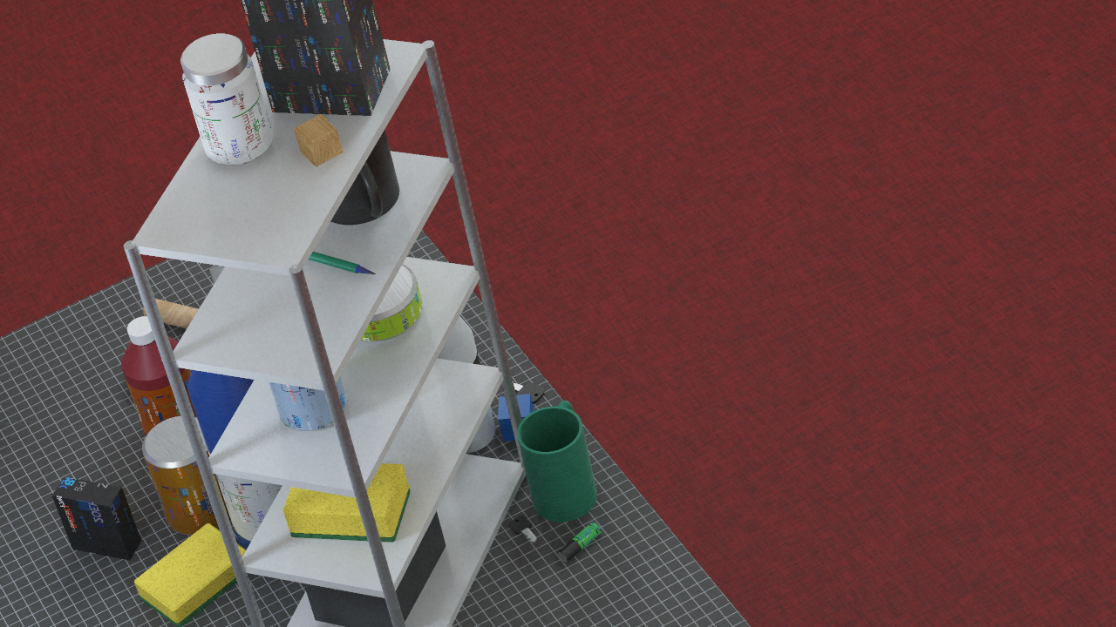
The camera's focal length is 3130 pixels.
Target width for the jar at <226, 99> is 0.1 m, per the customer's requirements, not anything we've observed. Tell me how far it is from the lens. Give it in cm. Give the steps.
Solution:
True span: about 6.2 cm
Edge pixels: (192, 109), (259, 89)
Apparent span = sqrt((259 - 192)^2 + (109 - 89)^2) = 70 px
Depth = focal length * true span / apparent span = 3130 * 6.2 / 70 = 277.2 cm
